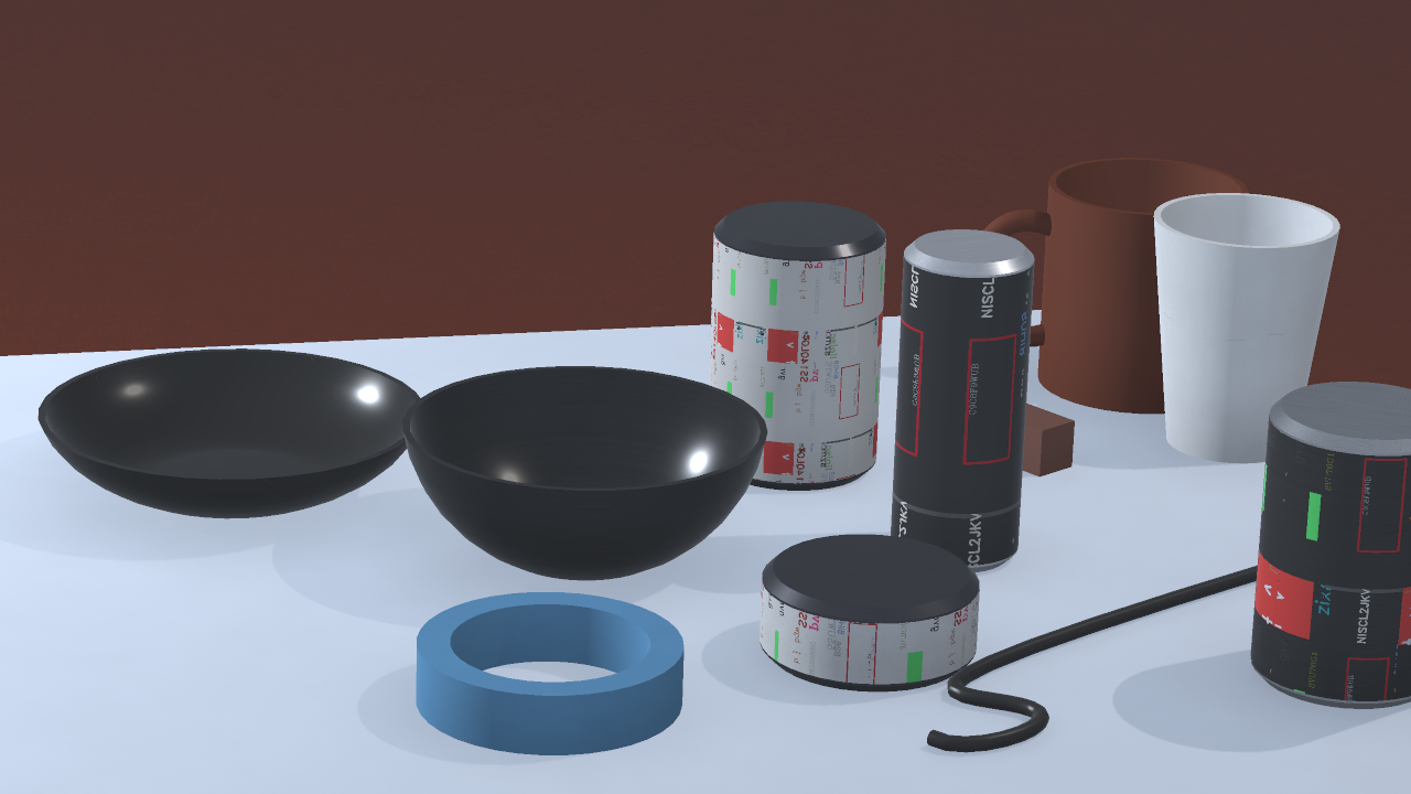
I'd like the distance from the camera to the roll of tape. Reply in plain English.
Along the camera's viewing axis, the roll of tape is 1.61m out.
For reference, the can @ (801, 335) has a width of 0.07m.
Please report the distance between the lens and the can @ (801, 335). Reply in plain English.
The distance from the camera to the can @ (801, 335) is 1.77m.
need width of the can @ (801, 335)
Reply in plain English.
The span of the can @ (801, 335) from edge to edge is 0.07m.
